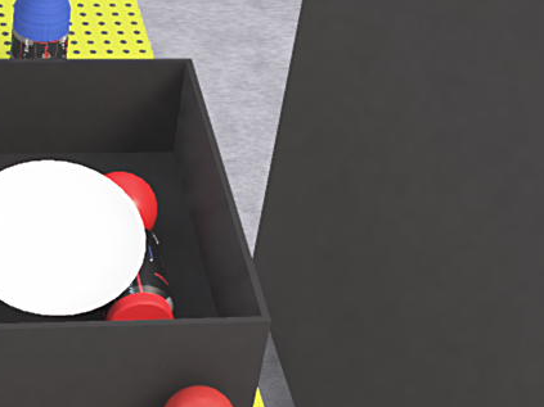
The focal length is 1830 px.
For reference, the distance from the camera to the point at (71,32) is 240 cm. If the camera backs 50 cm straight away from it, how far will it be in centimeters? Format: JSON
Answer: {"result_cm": 290}
